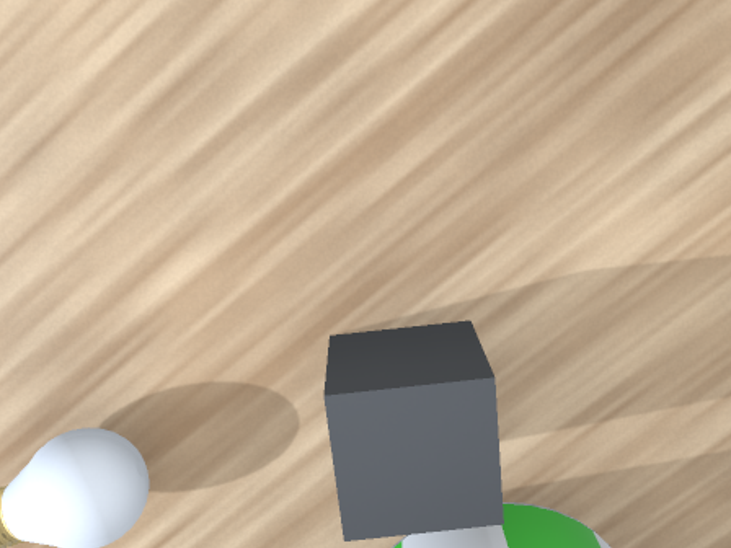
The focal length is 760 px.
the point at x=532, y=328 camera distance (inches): 7
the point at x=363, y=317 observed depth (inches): 7
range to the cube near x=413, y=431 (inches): 6
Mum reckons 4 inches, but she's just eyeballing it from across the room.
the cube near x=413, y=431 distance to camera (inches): 6
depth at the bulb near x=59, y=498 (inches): 6
